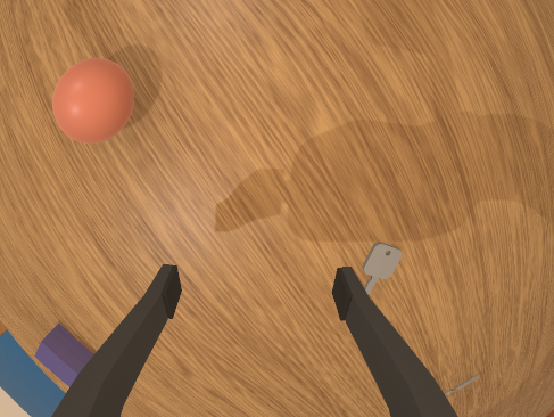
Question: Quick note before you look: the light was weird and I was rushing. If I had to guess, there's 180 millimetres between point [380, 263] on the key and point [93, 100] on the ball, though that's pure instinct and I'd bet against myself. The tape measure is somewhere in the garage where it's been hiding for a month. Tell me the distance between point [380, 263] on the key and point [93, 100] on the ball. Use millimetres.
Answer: 195 millimetres

